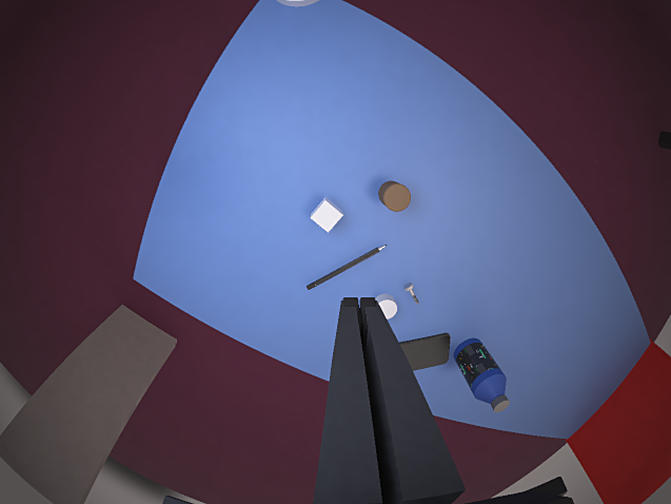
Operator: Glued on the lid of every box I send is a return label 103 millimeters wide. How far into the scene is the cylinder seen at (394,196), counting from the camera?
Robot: 348 millimeters
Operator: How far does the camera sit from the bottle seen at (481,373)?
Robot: 398 millimeters
